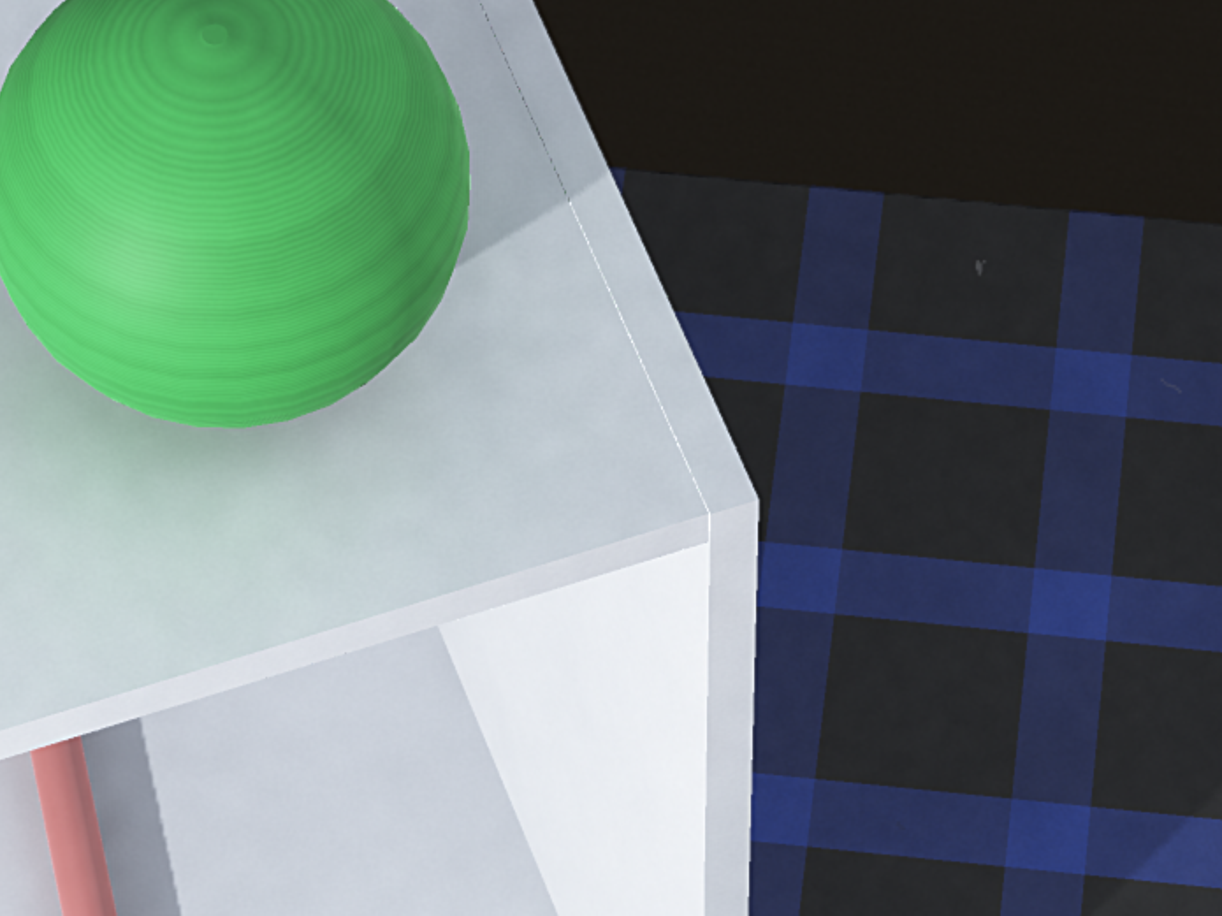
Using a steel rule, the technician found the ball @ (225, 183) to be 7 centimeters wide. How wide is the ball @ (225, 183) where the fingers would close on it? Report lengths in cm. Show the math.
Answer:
Actual size: about 7.0 cm, as given
There's nothing to calculate: the width is 7.0 cm.
